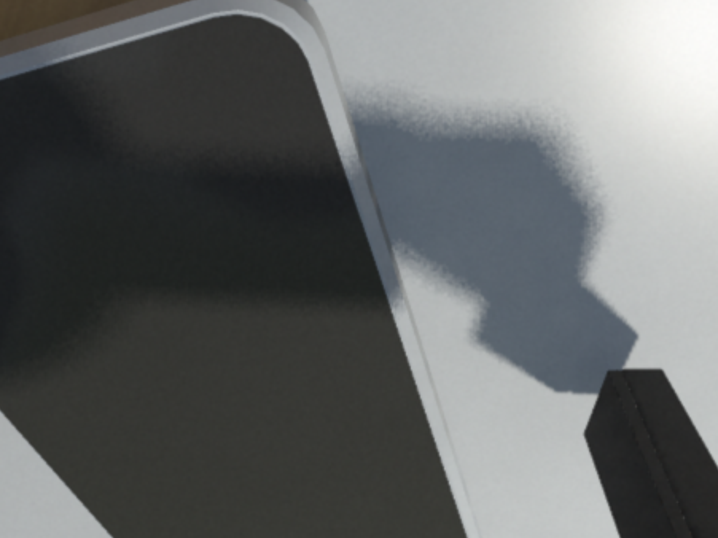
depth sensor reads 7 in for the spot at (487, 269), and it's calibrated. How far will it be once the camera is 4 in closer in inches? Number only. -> 3
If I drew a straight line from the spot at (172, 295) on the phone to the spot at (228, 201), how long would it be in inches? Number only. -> 1
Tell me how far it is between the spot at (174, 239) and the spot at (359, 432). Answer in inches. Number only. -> 3
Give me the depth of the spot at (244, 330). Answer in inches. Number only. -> 7
